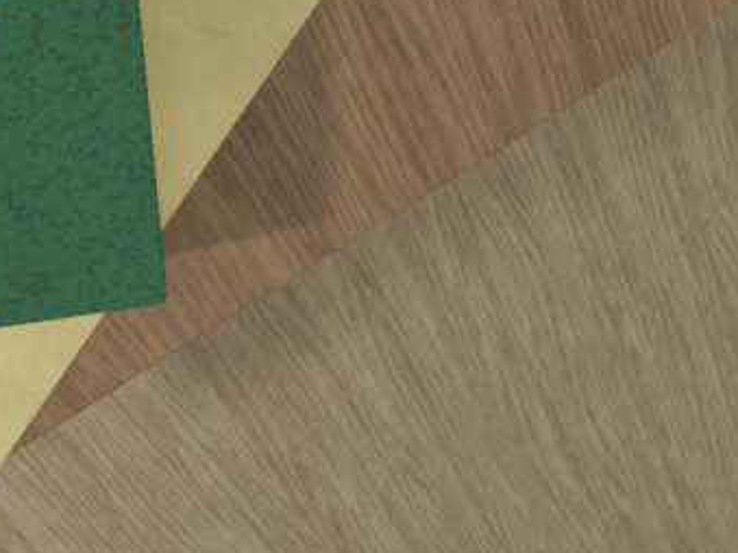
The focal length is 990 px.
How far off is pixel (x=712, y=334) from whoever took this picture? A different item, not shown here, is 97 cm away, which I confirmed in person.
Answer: Pixel (x=712, y=334) sits 133.3 cm from the camera.
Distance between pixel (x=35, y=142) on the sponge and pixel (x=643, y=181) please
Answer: Between pixel (x=35, y=142) on the sponge and pixel (x=643, y=181), the distance is 101.4 cm.
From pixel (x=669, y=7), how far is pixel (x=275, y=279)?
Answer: In the real scene, pixel (x=669, y=7) and pixel (x=275, y=279) are separated by 17.8 cm, point to point.
